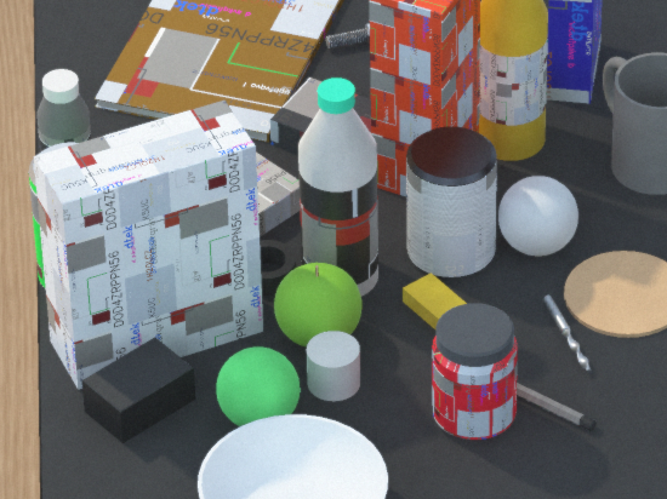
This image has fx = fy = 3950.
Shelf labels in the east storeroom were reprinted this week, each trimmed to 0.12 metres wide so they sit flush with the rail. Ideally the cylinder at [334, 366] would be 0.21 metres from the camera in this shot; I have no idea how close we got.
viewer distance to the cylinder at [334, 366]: 3.16 metres
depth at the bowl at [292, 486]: 3.1 metres
